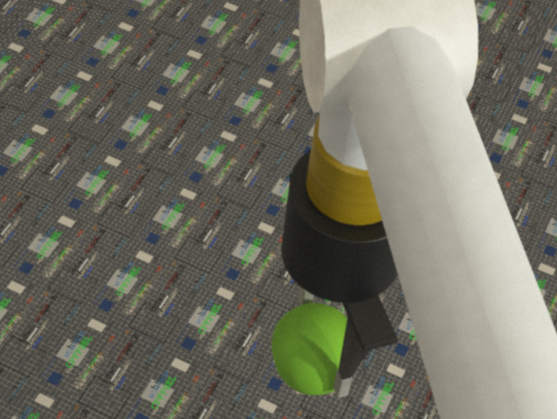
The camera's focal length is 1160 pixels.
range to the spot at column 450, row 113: 500 millimeters
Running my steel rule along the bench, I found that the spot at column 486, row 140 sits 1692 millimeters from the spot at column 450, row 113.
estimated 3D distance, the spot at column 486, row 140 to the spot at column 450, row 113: 1692 millimeters
